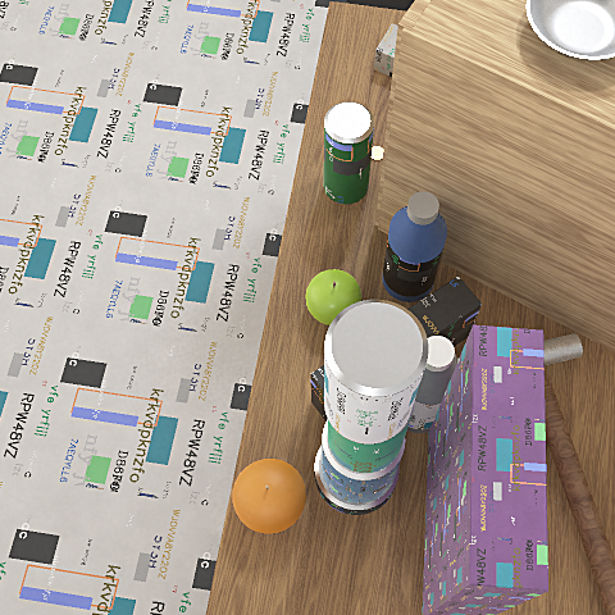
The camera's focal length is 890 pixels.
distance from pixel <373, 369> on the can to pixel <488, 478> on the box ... 13 centimetres
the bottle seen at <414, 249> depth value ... 89 centimetres
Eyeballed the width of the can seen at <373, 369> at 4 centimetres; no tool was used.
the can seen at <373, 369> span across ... 6 centimetres
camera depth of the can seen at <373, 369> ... 55 centimetres
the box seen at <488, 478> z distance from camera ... 61 centimetres
